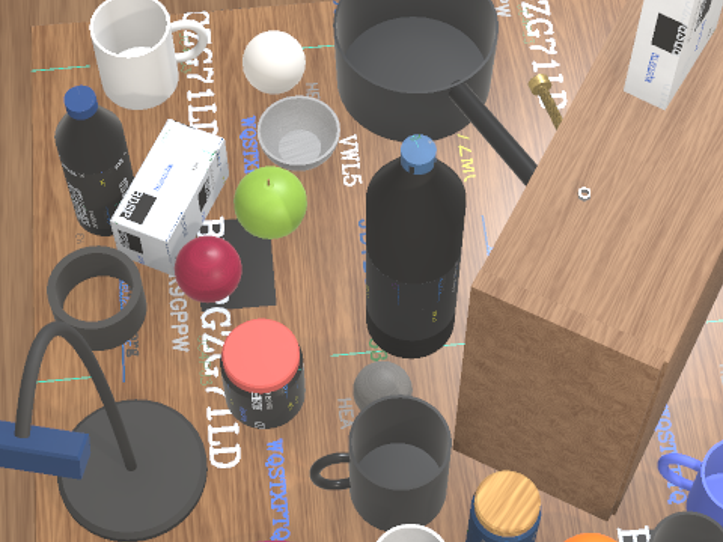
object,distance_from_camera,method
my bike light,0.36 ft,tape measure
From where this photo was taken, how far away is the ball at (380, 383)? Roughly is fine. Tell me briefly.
Maybe 5 ft.

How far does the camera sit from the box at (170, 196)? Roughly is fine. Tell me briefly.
Approximately 6 ft.

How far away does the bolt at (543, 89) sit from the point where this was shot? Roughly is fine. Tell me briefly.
6 ft.

